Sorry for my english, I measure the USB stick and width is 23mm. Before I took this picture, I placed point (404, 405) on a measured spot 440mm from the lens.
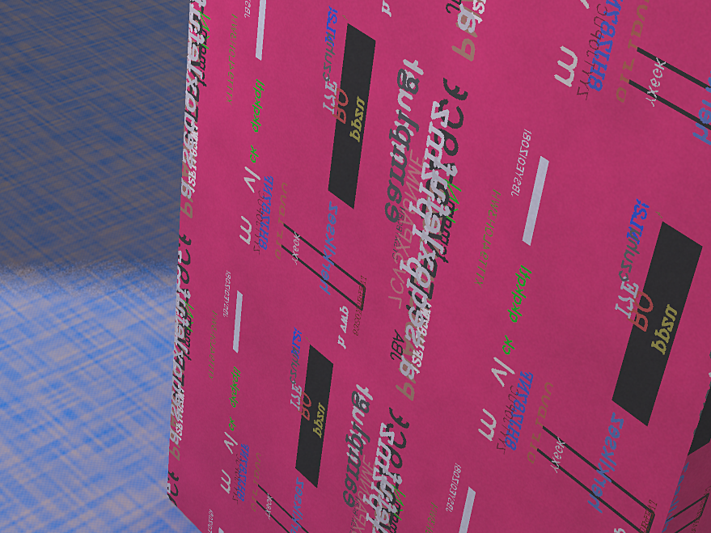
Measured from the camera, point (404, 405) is 440mm away.
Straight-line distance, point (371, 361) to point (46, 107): 442mm.
